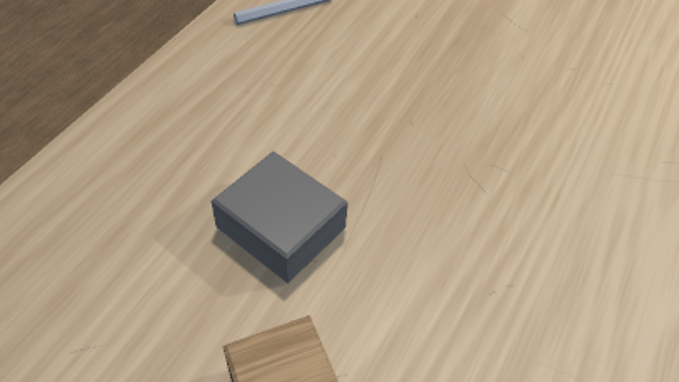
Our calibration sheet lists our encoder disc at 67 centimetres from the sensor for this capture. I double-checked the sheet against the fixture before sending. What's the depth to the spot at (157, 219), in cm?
About 25.7 centimetres
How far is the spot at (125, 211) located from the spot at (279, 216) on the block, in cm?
About 7.2 centimetres
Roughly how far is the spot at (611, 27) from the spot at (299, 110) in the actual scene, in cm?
About 18.9 centimetres
